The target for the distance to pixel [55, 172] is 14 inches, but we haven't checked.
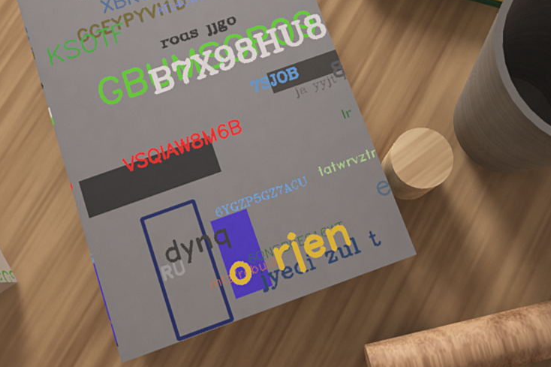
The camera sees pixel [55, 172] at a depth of 12 inches.
